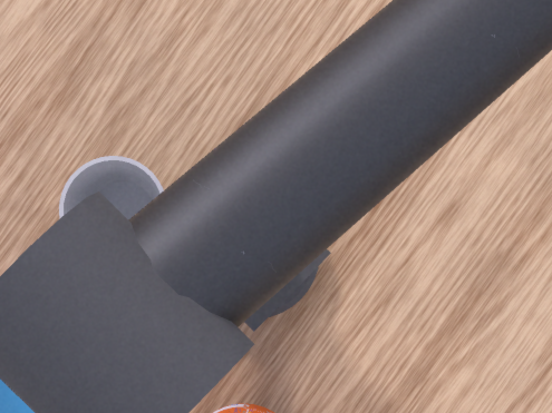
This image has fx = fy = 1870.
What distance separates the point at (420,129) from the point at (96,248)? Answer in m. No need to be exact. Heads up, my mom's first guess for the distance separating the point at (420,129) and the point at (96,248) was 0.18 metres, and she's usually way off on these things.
That's roughly 0.13 metres.

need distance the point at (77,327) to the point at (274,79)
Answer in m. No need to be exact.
They're about 0.74 metres apart.

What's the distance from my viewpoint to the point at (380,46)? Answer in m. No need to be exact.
I'd estimate 0.7 metres.

